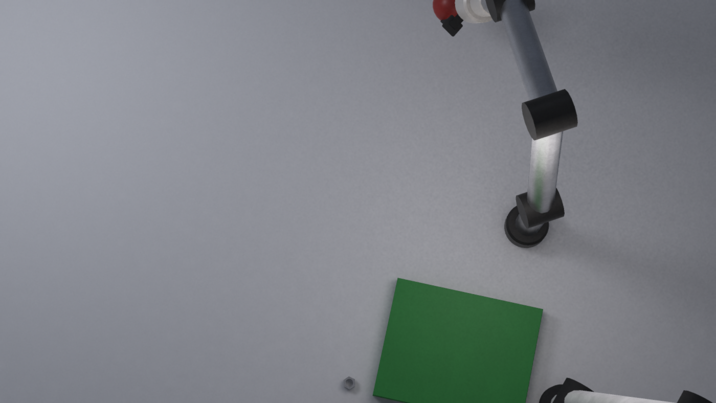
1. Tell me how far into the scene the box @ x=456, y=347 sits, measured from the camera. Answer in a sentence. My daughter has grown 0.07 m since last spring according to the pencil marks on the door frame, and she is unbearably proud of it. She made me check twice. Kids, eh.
I'd estimate 2.16 m.
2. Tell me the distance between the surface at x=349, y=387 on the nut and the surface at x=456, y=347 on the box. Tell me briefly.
~0.19 m
